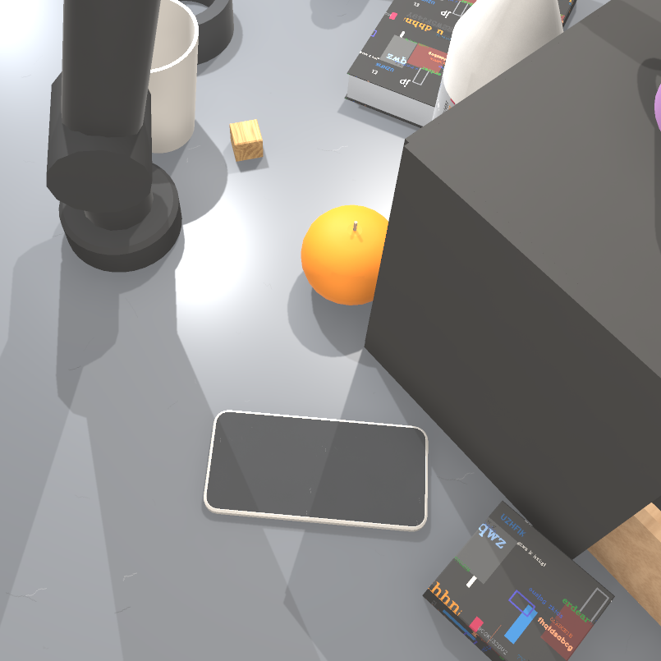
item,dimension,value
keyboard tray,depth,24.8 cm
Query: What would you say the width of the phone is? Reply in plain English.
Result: I'd say 7.6 cm.
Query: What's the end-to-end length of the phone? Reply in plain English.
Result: Roughly 15.6 cm.
